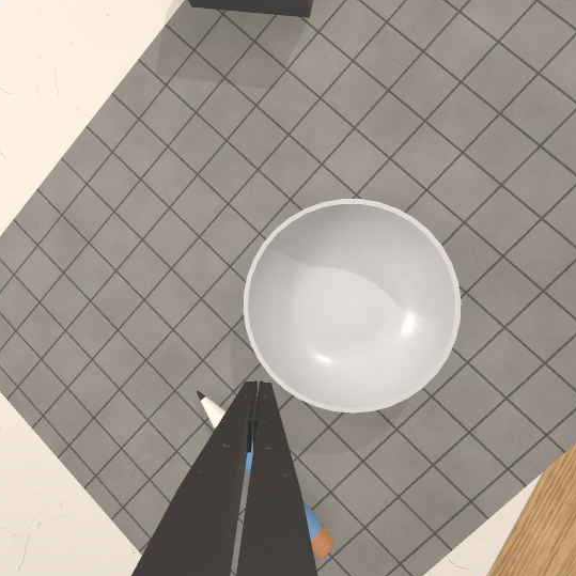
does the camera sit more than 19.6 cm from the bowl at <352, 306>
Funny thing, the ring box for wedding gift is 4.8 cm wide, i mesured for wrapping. Yes.
